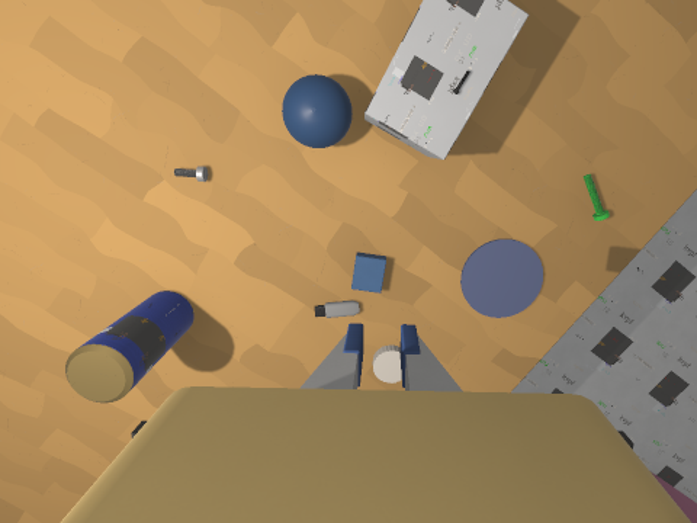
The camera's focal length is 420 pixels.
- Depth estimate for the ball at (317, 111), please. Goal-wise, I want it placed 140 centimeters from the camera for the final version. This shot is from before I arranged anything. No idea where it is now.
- 35.4 centimeters
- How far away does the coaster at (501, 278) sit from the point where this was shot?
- 44.8 centimeters
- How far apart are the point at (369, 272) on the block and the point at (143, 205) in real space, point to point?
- 24.3 centimeters
